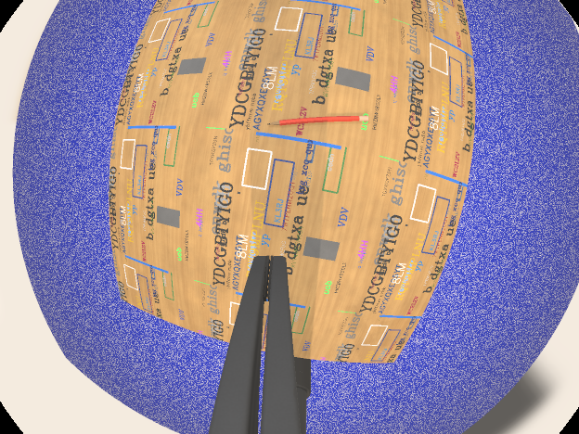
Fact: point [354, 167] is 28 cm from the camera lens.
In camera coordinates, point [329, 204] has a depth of 29 cm.
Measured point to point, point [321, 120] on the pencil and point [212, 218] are 21 cm apart.
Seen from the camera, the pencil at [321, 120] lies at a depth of 26 cm.
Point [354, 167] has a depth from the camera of 28 cm.
